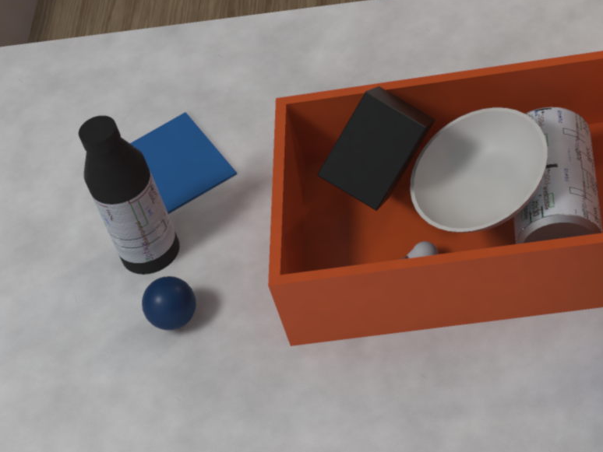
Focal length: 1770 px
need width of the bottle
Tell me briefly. roughly 0.05 m
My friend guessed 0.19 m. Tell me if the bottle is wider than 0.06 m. no
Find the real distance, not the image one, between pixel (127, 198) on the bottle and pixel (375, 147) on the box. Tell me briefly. ~0.2 m
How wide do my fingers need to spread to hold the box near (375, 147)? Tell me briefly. The box near (375, 147): about 0.06 m.
